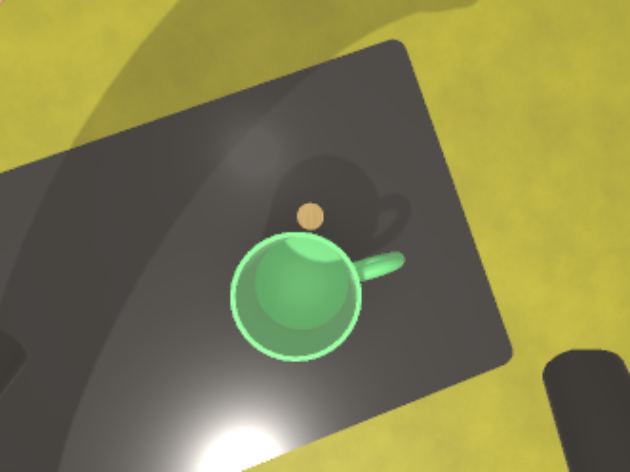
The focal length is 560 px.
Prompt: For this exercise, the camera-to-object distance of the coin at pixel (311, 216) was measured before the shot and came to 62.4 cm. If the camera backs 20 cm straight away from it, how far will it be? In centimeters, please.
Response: 82.4

